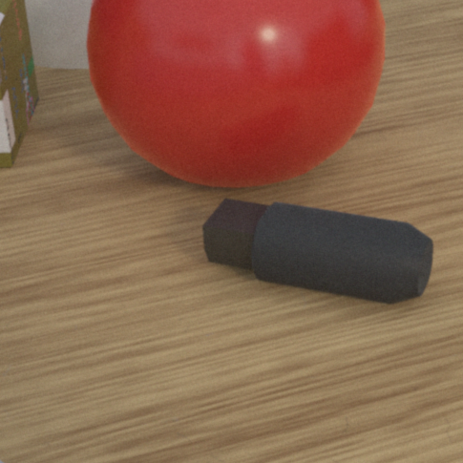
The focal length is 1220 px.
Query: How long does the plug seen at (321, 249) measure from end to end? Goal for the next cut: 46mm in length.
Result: 54mm.
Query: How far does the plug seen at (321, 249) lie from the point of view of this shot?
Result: 274mm from the camera.
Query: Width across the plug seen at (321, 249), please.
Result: 19mm, roughly.
